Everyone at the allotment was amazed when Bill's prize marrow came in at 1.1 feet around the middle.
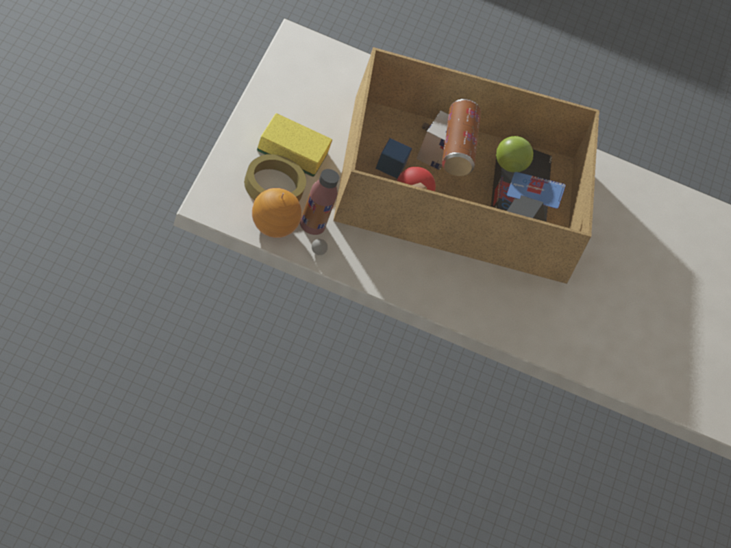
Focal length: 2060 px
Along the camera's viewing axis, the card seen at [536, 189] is 11.1 feet out.
